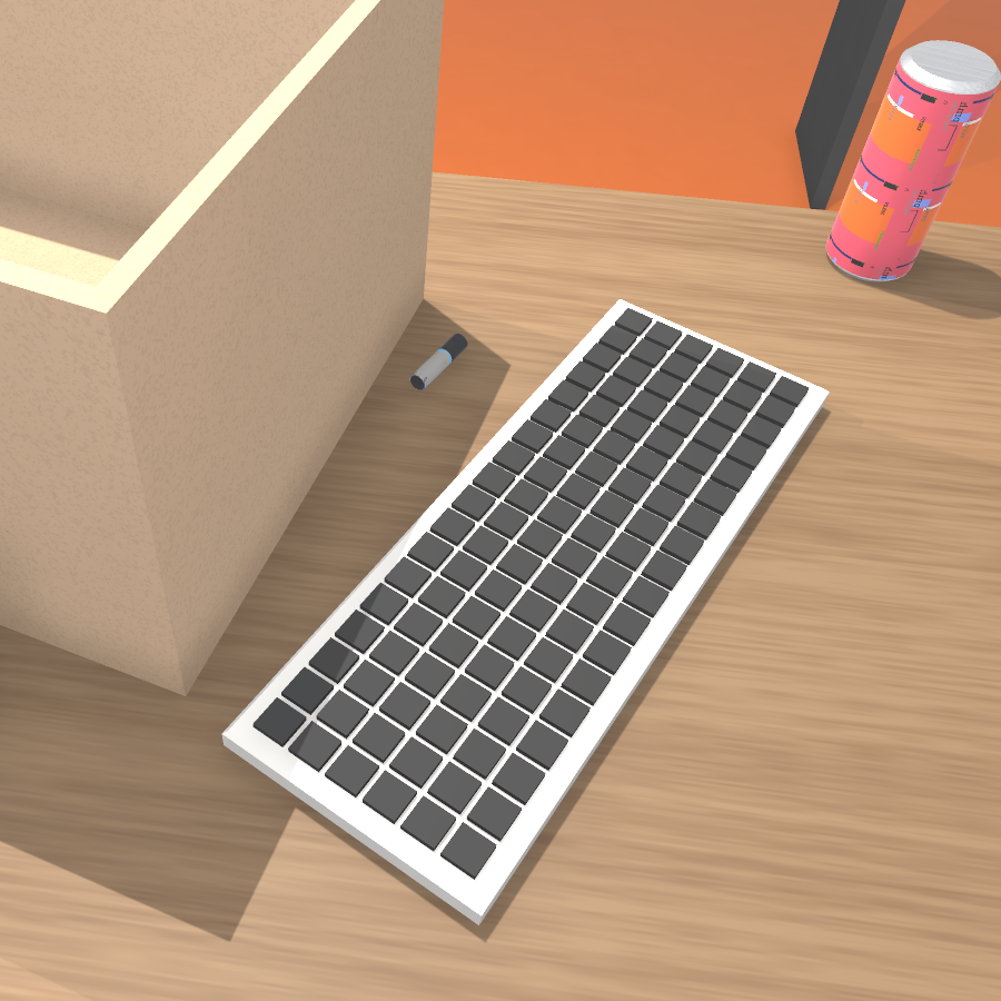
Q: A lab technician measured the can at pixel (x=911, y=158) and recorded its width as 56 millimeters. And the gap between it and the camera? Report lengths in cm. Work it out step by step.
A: Actual size ≈ 5.6 cm, as given
Opposite edges: (867, 141), (952, 180)
Size in the image = √((952 − 867)² + (180 − 141)²) = 94 px
Focal length ≈ 1120 px
Distance = focal length × actual size ÷ size in the image = 1120 × 5.6 ÷ 94 = 66.7 cm
